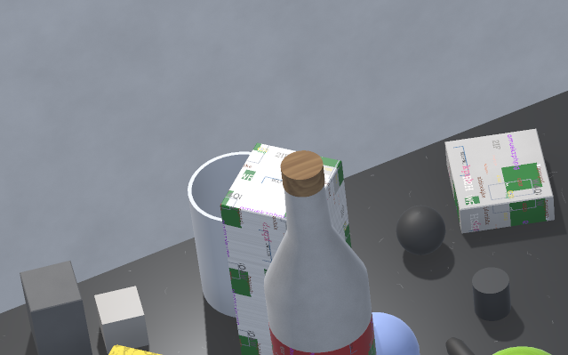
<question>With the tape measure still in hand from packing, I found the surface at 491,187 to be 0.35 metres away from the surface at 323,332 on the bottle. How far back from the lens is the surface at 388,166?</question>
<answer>2.93 metres.</answer>
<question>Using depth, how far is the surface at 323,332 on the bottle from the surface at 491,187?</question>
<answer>0.35 metres.</answer>
